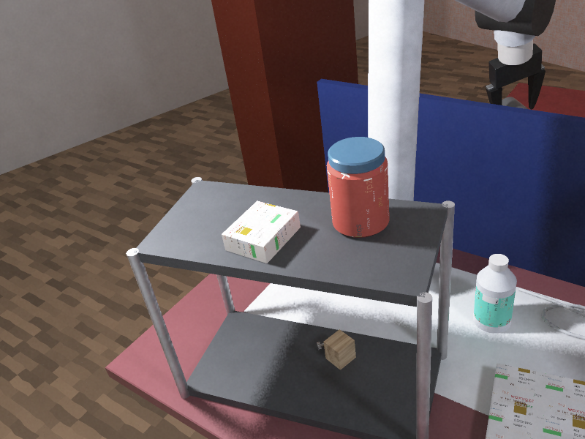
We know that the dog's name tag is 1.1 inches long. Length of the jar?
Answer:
5 inches end to end.
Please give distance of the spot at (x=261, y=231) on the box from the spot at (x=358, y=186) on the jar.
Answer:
approx 5.5 inches
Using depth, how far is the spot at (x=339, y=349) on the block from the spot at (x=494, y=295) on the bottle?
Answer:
Straight line: 10.6 inches.
